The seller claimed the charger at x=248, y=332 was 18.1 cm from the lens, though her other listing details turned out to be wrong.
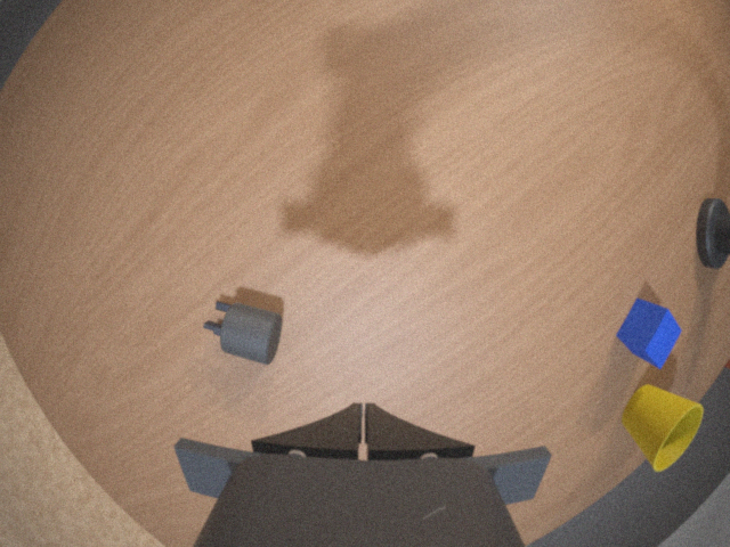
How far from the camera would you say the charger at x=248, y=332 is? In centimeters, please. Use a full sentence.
The camera is separated from the charger at x=248, y=332 by 20.5 centimetres.
